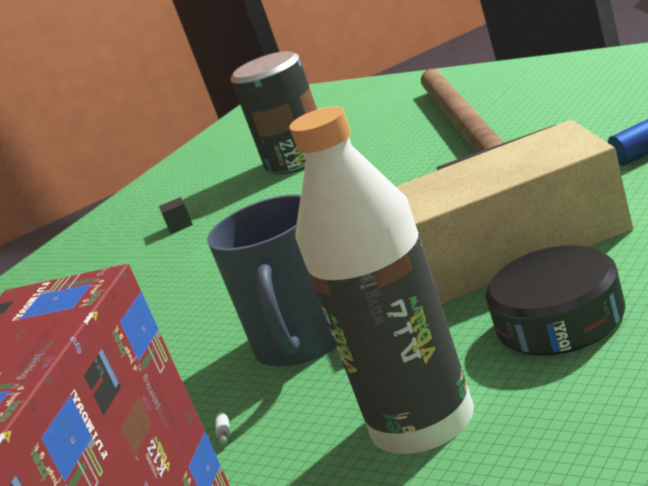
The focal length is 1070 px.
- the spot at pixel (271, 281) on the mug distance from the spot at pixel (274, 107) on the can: 409mm.
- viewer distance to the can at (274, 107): 1079mm.
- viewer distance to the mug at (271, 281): 705mm.
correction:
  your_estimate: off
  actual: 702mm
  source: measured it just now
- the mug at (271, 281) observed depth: 702mm.
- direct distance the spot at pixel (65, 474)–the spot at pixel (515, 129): 707mm.
